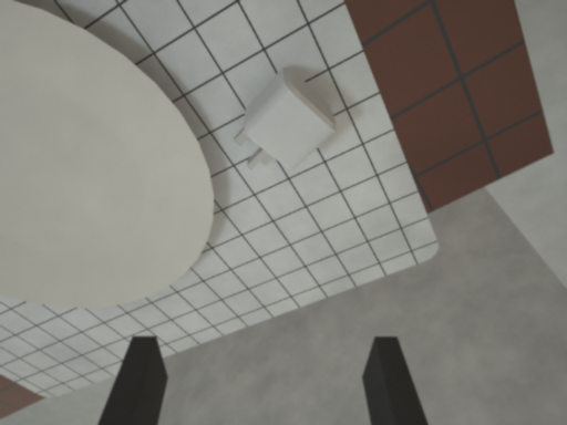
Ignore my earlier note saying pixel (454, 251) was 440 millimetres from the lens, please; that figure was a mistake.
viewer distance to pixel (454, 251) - 659 millimetres
